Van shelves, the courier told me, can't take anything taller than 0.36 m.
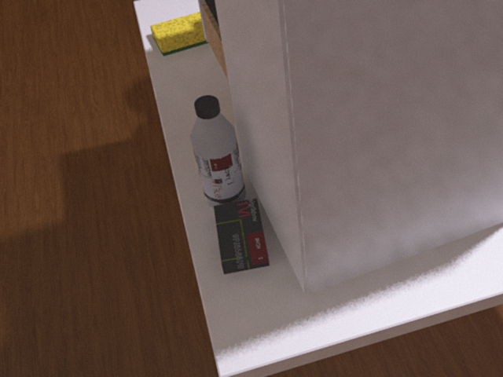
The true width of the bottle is 0.05 m.
